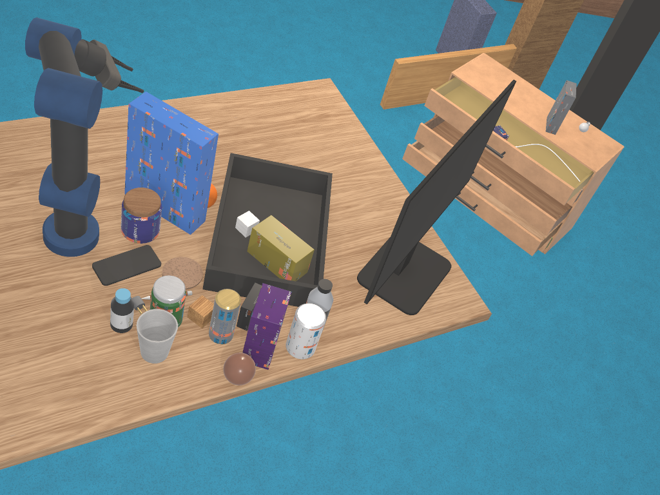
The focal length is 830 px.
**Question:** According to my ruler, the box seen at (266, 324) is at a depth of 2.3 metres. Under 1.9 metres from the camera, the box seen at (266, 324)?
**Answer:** no

